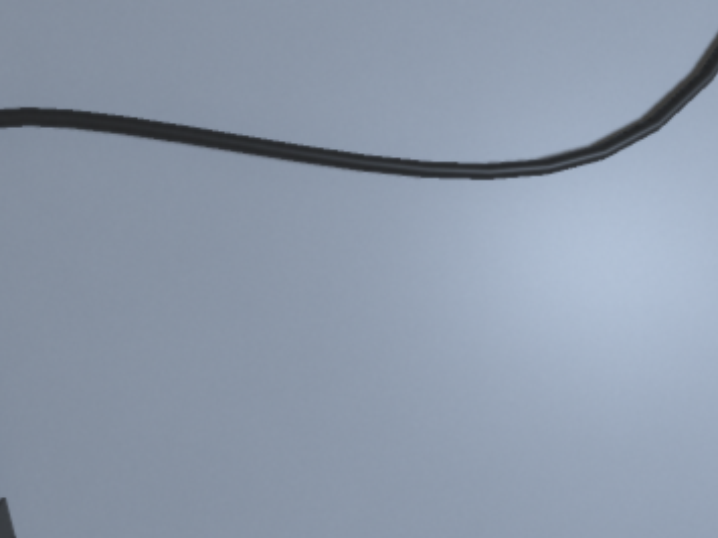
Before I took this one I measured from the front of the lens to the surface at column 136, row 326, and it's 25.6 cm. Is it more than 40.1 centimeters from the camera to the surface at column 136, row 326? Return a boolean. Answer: False
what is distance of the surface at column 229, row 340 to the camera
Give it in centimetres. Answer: 26.4 centimeters
